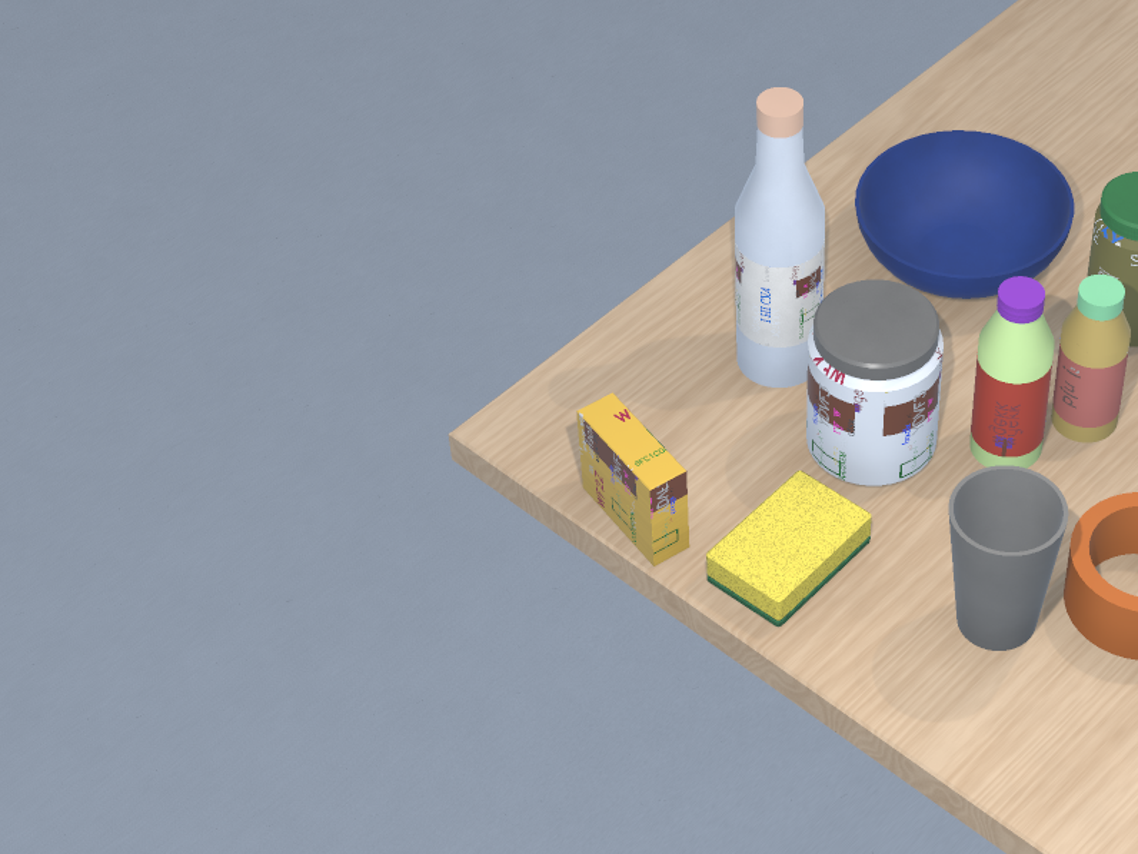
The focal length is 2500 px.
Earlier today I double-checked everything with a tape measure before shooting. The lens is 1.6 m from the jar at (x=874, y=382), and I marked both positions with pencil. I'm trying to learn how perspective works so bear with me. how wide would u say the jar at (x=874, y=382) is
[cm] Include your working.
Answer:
Distance from the camera ≈ 160.0 cm (your figure)
Edges: (808, 381), (940, 384)
Size in pixels = √((940 − 808)² + (384 − 381)²) = 132 px
Physical size = distance from the camera × size in pixels ÷ focal length = 160.0 × 132 ÷ 2500 = 8.4 cm
